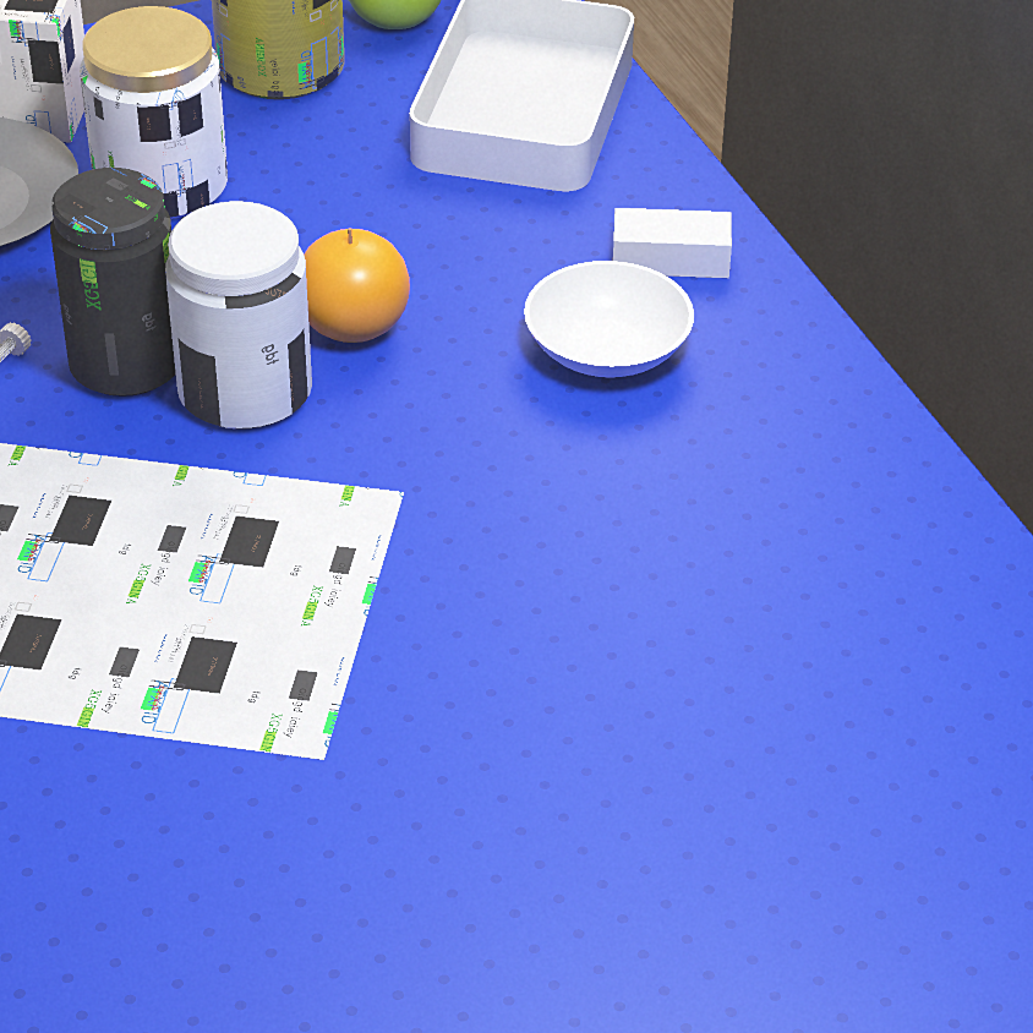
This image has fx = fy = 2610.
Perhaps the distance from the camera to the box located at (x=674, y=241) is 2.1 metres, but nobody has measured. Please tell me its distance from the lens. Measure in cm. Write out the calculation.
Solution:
Real size ≈ 4.2 cm
Edges: (671, 276), (673, 211)
Size in pixels = √((673 - 671)² + (276 - 211)²) = 65 px
Distance from the camera = focal length × real size / size in pixels = 2610 × 4.2 / 65 = 168.6 cm
